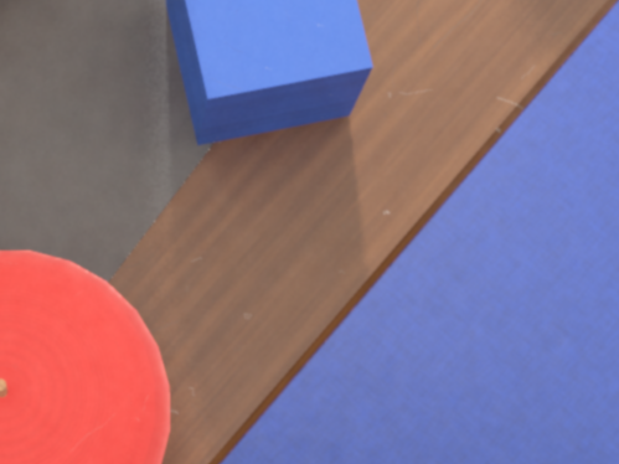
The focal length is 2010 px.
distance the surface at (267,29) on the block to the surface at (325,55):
1.5 cm.
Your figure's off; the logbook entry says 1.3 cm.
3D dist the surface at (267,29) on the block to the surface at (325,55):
1.3 cm.
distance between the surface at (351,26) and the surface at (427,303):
80.6 cm.
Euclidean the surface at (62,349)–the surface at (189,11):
8 cm.
